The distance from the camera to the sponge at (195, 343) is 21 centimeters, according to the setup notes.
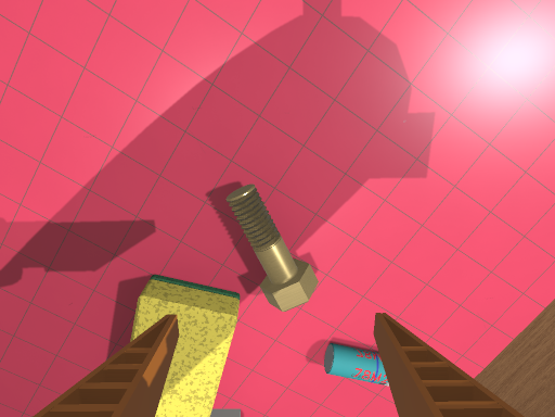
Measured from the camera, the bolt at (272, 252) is 20 centimeters away.
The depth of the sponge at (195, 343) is 21 centimeters.
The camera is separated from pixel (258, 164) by 21 centimeters.
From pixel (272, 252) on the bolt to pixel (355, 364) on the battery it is 10 centimeters.
